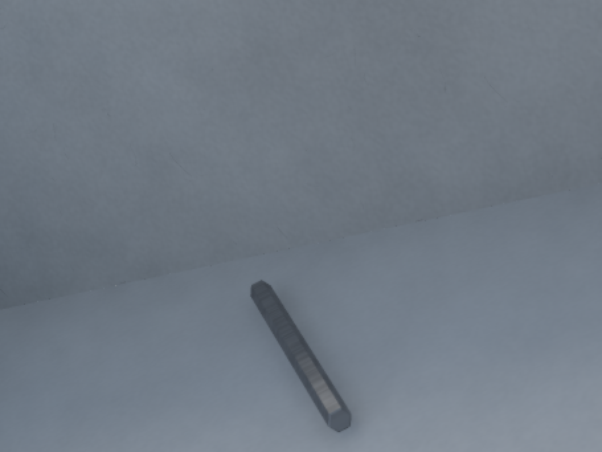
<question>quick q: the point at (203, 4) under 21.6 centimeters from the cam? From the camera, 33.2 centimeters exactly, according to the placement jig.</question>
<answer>no</answer>
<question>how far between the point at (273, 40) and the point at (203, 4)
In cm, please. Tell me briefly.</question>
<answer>The 3D distance between the point at (273, 40) and the point at (203, 4) comes to 1.1 centimeters.</answer>
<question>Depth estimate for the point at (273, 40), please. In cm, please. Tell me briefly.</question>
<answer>The point at (273, 40) is at a depth of 33 centimeters.</answer>
